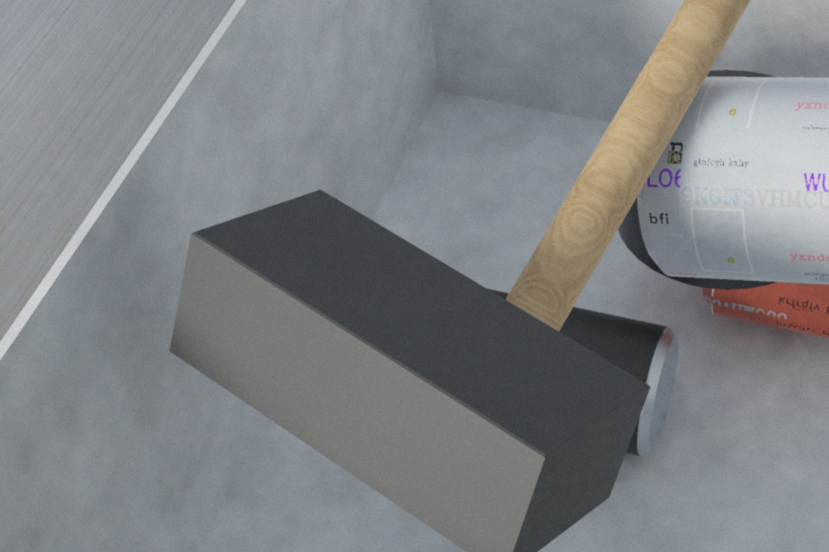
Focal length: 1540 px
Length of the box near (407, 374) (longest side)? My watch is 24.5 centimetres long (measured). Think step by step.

Distance from the camera: about 57.8 cm
Endpoints: (188, 249), (606, 499)
Span in the image = sqrt((606 - 188)^2 + (499 - 249)^2) = 487 px
Physical span = distance from the camera * span in the image / focal length = 57.8 * 487 / 1540 = 18.3 cm
